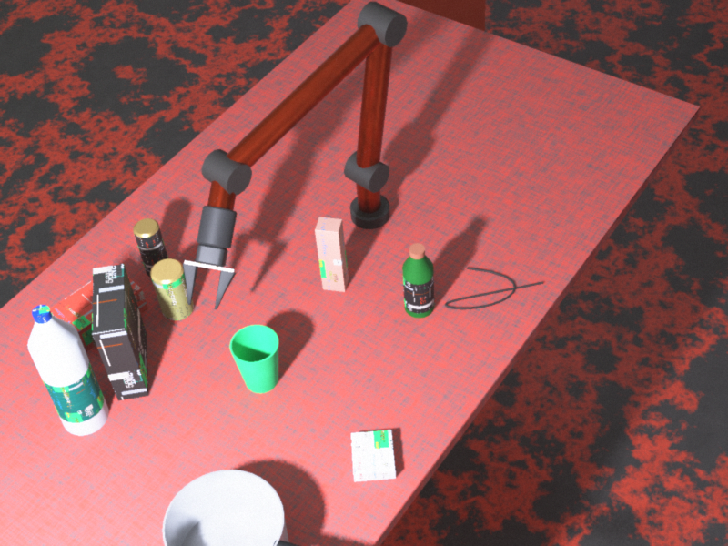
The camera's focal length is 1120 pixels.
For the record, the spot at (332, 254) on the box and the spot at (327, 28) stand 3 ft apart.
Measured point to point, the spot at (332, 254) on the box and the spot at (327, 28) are 3 ft apart.
